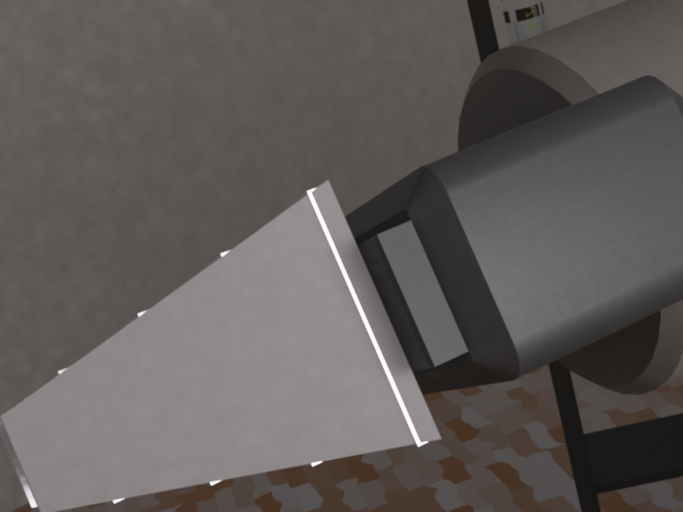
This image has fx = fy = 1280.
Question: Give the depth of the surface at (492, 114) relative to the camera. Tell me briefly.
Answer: Looks like 23.1 centimetres.

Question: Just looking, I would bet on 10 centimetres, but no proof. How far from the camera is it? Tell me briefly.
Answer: Close to 23.1 centimetres.

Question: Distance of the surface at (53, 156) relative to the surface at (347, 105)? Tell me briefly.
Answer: ~101.6 centimetres

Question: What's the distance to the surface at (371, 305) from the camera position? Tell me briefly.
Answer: Roughly 16.8 centimetres.

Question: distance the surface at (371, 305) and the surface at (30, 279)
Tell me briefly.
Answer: I get 315.2 centimetres.

